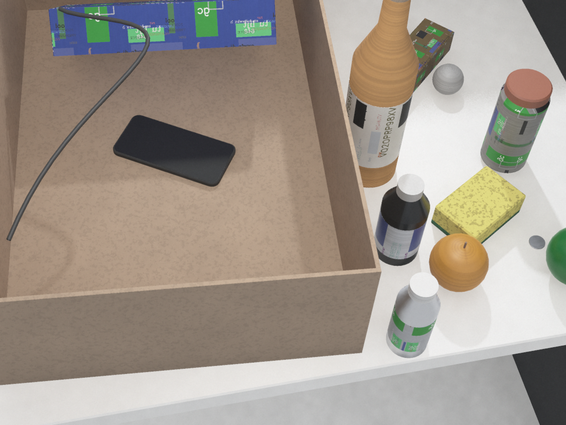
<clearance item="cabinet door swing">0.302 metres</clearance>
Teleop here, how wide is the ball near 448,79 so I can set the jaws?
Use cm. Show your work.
Distance from the camera ≈ 122.0 cm
Opposite edges: (432, 79), (463, 79)
Size in the image = 463 − 432 = 31 px
Focal length ≈ 890 px
True size = distance from the camera × size in the image ÷ focal length = 122.0 × 31 ÷ 890 = 4.2 cm
